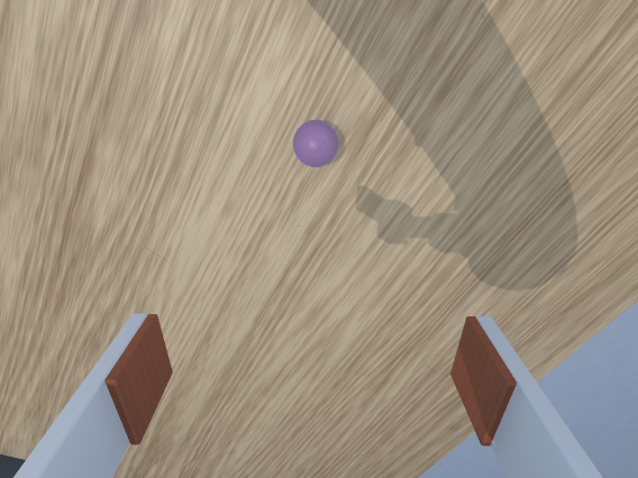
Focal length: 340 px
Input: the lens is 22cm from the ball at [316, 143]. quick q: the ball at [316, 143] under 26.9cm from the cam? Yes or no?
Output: Yes.
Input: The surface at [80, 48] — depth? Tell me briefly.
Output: 21.7cm.
